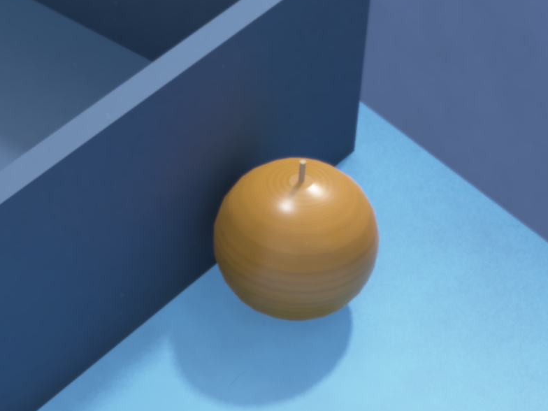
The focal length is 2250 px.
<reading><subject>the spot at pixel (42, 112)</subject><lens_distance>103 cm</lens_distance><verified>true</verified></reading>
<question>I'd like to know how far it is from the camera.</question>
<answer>103 cm</answer>
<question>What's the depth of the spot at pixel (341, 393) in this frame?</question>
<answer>90.9 cm</answer>
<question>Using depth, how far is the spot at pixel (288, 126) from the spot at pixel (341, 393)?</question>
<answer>12.3 cm</answer>
